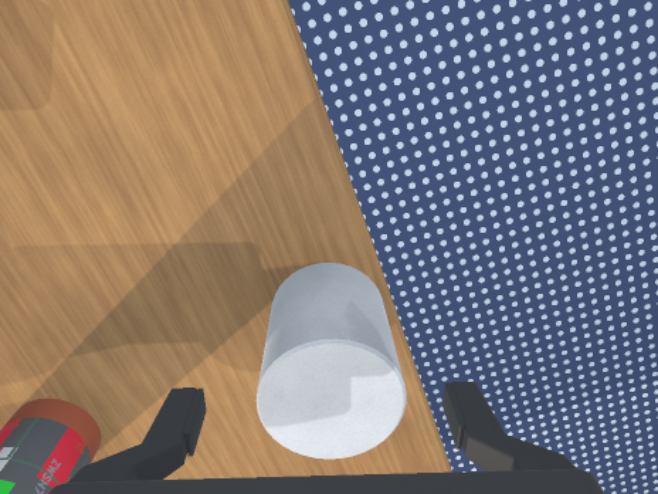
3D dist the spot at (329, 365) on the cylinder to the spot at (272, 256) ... 7.8 centimetres
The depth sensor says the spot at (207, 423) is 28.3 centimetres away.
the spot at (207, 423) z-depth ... 28.3 centimetres
